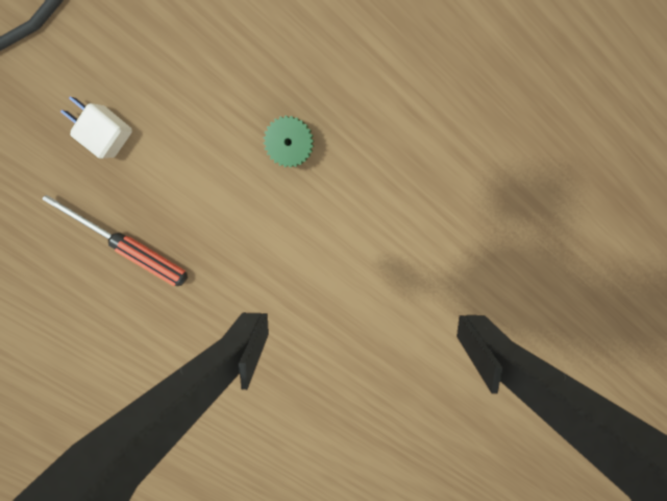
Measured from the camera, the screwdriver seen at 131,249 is 285mm away.
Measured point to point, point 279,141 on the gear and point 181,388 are 198mm apart.
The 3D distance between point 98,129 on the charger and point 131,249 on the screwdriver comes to 97mm.
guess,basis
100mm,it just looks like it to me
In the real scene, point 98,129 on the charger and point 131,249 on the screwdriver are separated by 97mm, point to point.
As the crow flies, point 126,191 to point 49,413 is 269mm.
